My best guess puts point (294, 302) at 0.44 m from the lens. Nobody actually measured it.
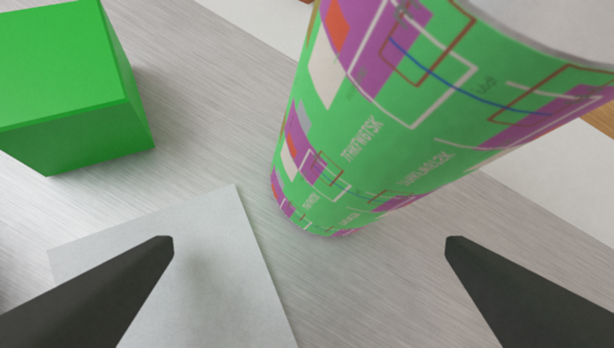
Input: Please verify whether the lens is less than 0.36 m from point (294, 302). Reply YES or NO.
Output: YES
